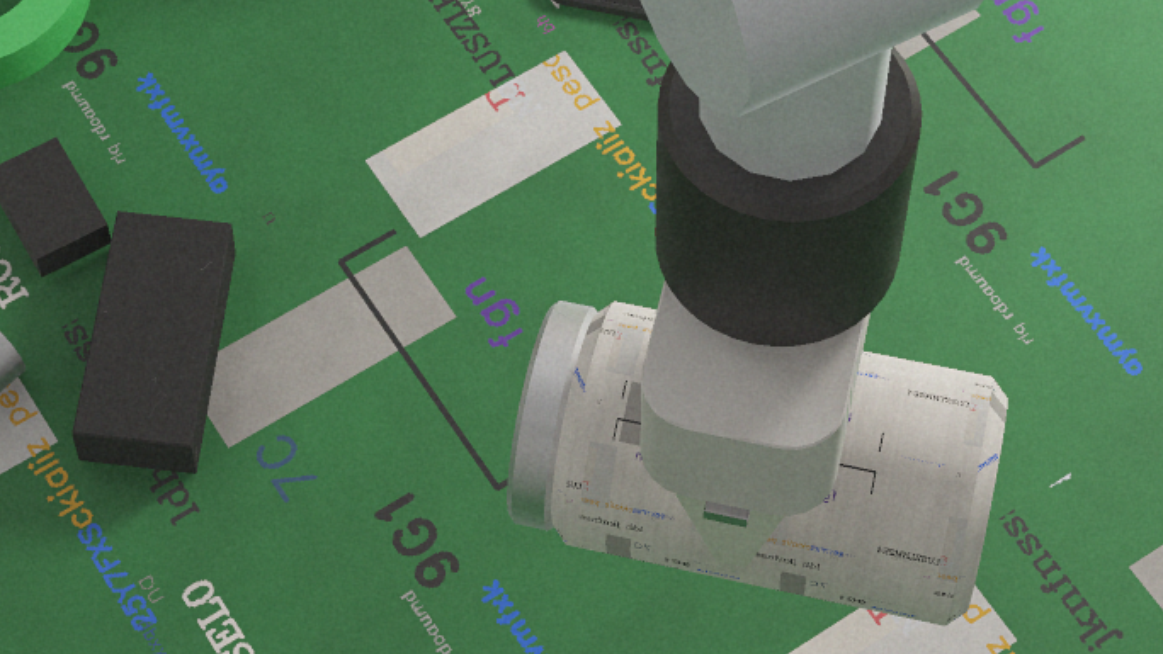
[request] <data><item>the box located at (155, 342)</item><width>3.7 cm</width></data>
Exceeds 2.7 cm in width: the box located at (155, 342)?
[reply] Yes
